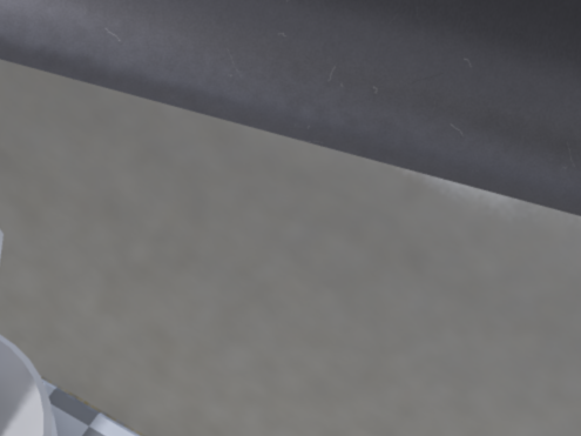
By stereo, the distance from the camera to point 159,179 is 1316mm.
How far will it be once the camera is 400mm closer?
That would be 916mm.
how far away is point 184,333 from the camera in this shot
1537mm from the camera.
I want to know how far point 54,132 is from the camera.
1357mm from the camera.
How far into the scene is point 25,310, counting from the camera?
It's 1740mm away.
